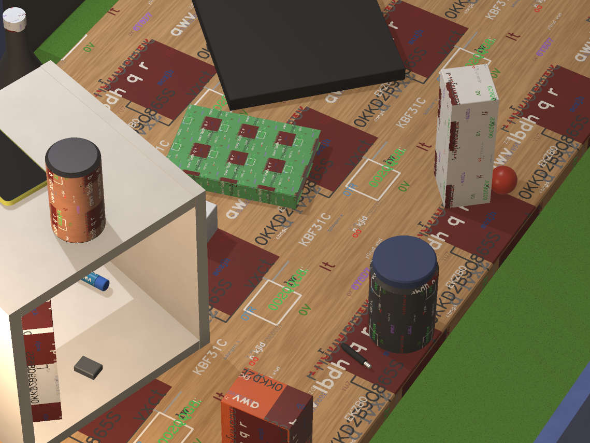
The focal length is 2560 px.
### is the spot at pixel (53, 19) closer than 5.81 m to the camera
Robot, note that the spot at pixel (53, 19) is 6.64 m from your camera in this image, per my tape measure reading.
no

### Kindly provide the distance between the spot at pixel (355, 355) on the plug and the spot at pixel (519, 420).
1.51 m

